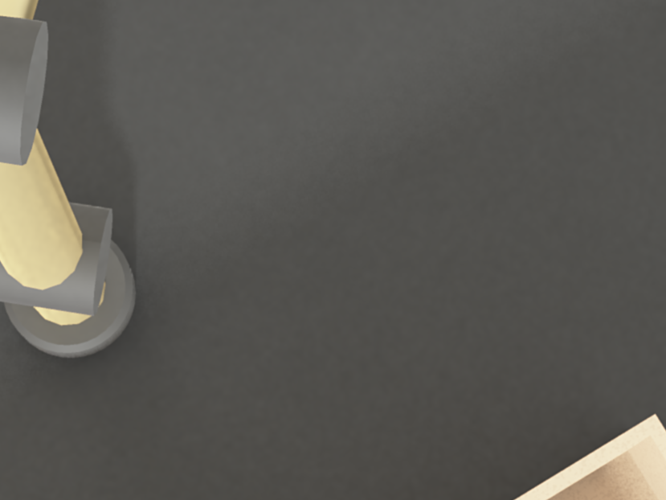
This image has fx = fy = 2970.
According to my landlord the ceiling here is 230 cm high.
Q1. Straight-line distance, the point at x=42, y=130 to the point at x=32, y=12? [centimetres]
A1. 58.1 cm

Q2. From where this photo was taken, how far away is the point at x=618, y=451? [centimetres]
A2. 160.3 cm

